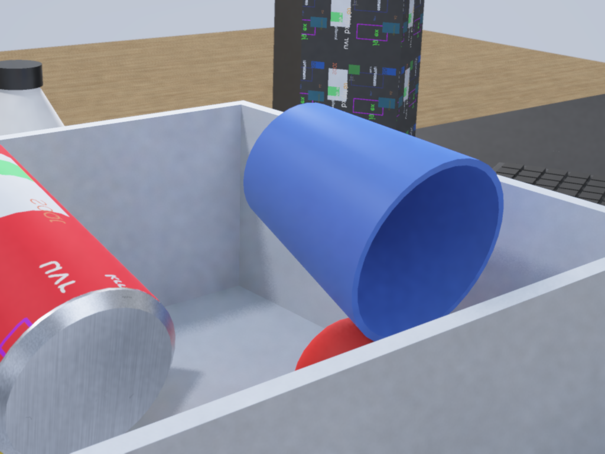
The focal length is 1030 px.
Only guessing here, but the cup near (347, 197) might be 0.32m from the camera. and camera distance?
Its depth is about 0.398m.
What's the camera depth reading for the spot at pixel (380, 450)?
Maybe 0.313m.
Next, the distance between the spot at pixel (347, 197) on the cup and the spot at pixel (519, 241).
The distance is about 0.114m.
